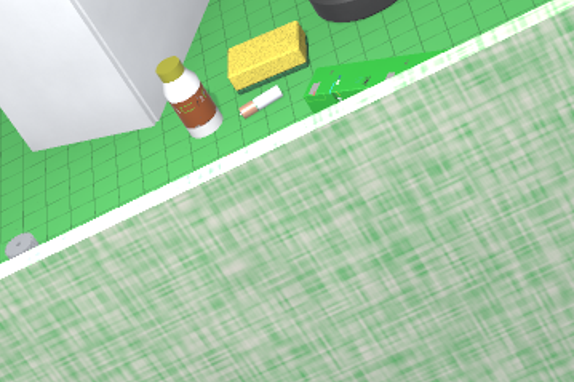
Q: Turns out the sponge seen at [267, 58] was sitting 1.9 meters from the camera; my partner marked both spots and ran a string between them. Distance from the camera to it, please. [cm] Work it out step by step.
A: Depth = 190.0 cm, as given
No estimate is needed, so the answer is 190.0 cm.
